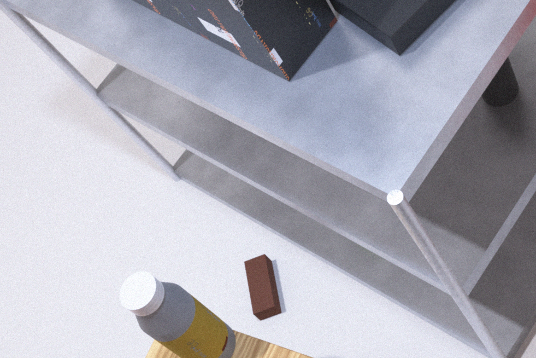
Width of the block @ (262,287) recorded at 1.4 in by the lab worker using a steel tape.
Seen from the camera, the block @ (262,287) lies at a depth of 52.2 in.
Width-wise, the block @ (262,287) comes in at 1.4 in.
